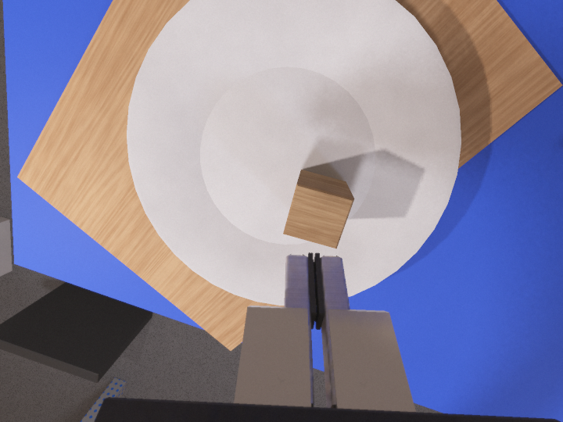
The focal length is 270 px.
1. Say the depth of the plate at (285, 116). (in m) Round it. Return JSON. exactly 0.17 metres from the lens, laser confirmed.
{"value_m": 0.17}
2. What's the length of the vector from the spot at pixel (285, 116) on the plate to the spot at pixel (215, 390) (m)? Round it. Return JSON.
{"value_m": 1.7}
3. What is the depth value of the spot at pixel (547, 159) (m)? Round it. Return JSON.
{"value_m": 0.17}
